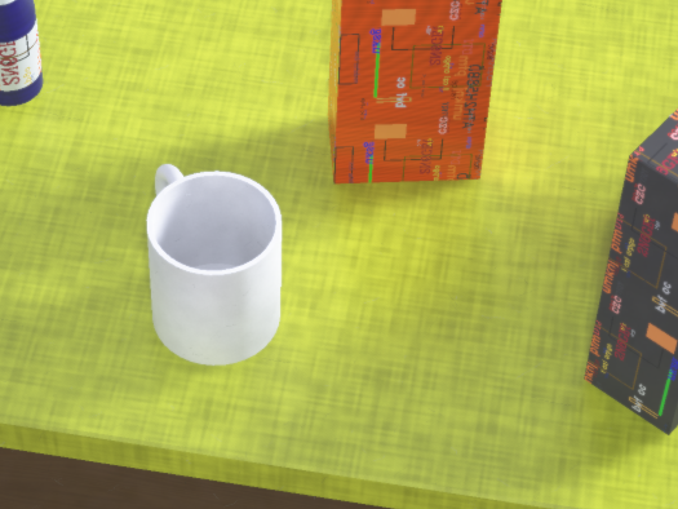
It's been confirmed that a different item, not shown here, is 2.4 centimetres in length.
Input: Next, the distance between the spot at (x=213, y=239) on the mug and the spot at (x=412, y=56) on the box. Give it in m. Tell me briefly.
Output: About 0.17 m.
